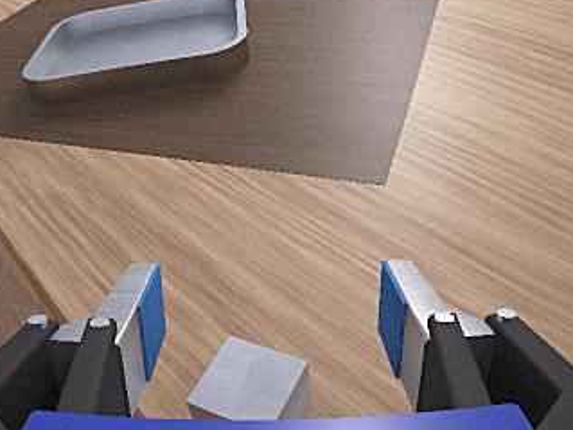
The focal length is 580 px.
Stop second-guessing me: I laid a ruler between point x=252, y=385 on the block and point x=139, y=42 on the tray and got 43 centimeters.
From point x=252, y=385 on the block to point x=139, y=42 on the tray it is 43 centimeters.
